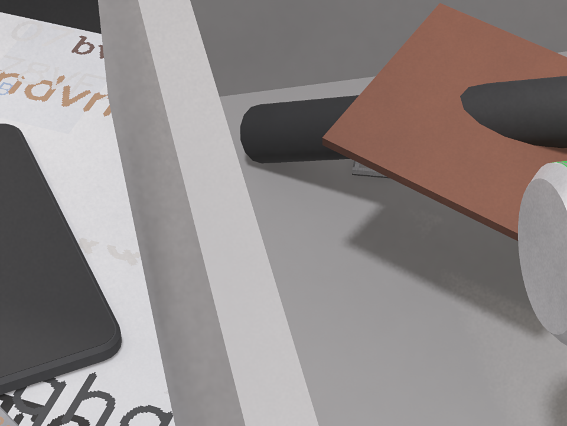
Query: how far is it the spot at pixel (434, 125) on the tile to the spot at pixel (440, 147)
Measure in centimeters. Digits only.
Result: 1
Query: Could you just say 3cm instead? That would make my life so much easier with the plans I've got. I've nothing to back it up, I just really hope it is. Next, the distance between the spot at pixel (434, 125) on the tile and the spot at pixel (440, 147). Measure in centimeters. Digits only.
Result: 1
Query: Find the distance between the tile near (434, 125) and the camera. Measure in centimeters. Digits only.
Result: 49
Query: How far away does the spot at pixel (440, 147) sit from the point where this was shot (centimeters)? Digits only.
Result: 48
